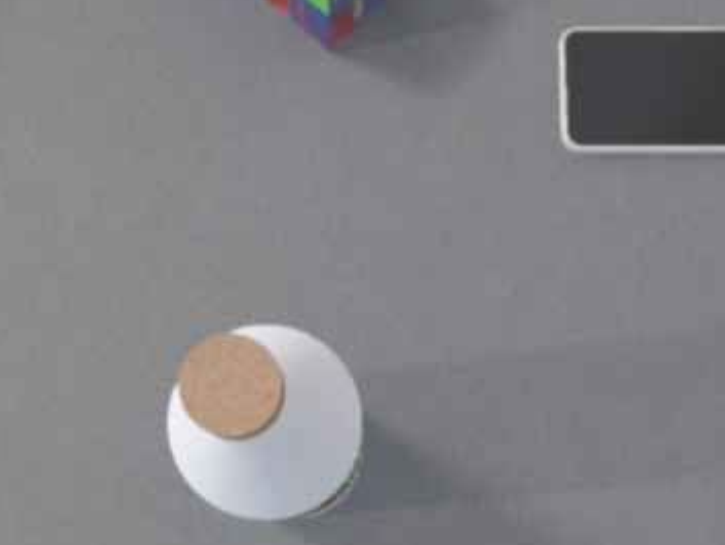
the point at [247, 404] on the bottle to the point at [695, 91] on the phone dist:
431 mm
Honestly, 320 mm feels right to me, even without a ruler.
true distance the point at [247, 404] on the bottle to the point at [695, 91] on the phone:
431 mm
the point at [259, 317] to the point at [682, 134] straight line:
270 mm
